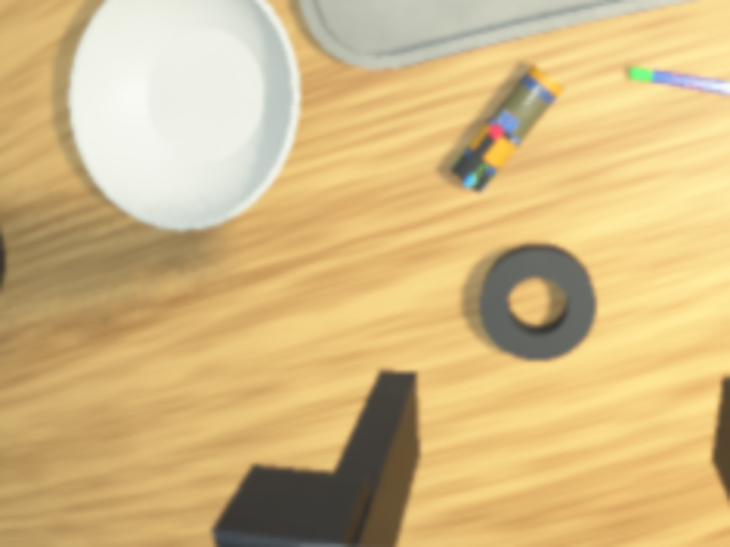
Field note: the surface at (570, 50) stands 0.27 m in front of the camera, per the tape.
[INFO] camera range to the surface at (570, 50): 0.27 m.
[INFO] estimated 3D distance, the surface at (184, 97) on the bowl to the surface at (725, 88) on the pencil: 0.23 m.
